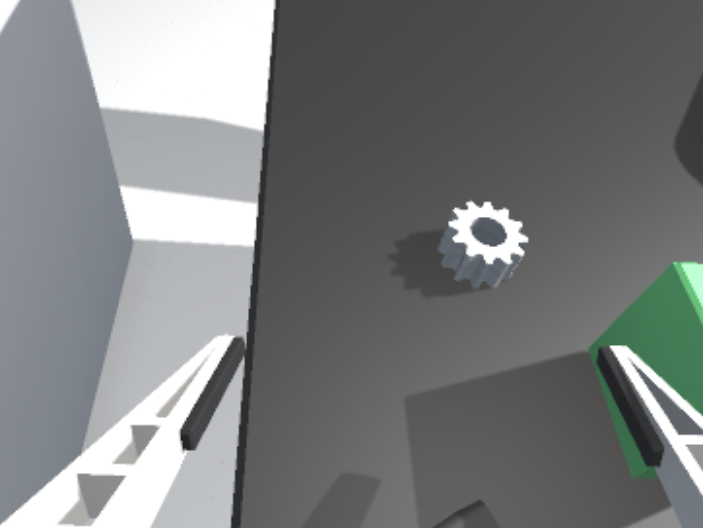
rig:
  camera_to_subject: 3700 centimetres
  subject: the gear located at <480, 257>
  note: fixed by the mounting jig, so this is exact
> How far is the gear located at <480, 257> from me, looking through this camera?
That 3700 centimetres doesn't fit this picture. I'd estimate 15.6 centimetres.
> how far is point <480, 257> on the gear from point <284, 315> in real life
5.6 centimetres
